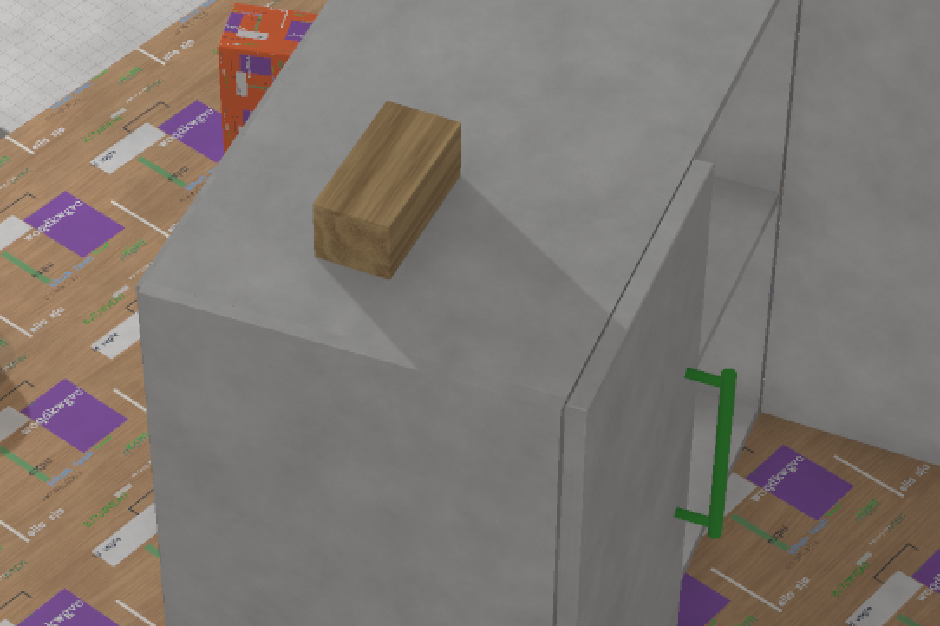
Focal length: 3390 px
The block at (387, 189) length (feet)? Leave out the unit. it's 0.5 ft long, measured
0.5
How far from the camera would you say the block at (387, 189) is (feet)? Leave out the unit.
8.9
